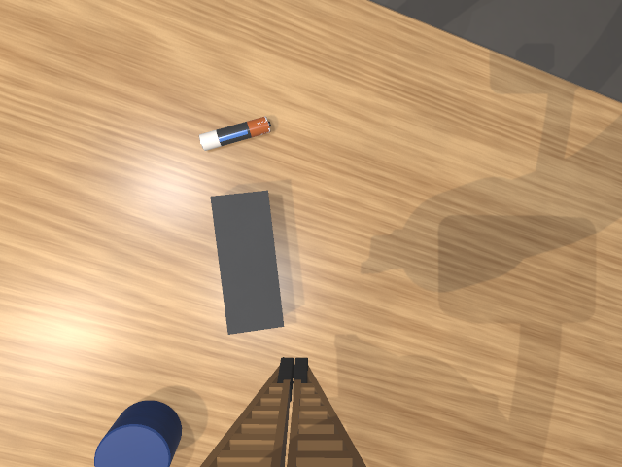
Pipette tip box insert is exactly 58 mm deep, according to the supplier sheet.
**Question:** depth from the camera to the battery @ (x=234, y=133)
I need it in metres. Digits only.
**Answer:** 0.23

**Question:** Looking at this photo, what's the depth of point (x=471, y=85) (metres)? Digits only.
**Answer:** 0.255

